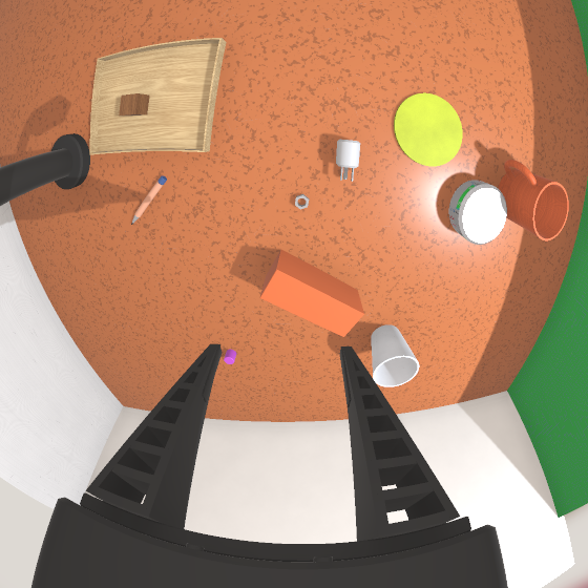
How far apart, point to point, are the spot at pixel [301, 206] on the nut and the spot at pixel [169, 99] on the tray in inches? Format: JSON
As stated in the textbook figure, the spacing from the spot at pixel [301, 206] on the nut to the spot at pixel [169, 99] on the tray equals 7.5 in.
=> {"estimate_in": 7.5}
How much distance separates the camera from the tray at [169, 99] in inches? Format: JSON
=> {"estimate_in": 7.9}
